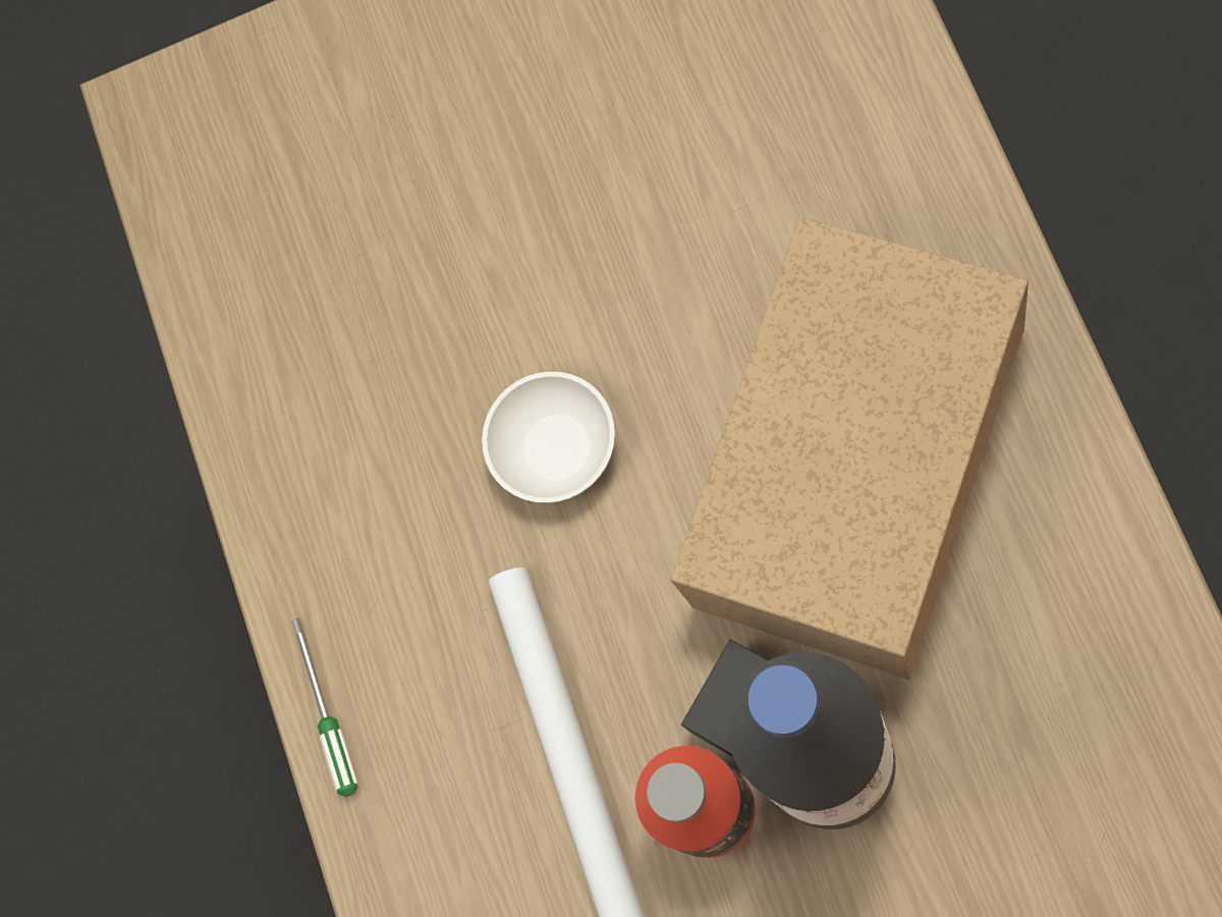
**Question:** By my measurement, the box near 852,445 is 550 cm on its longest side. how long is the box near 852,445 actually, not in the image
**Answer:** I think there's been a mix-up: it looks like 23.4 cm, not 550 cm.

